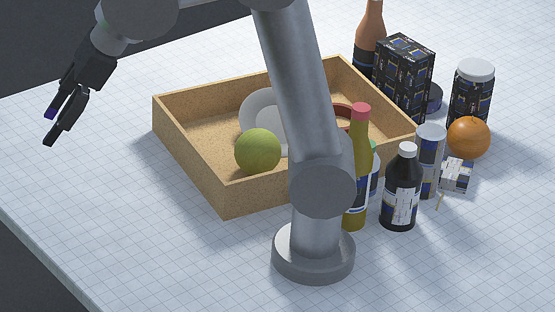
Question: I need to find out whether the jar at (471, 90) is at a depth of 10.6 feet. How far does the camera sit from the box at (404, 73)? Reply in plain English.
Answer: 7.1 feet or so.

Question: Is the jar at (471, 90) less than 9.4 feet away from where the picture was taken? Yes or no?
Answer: yes

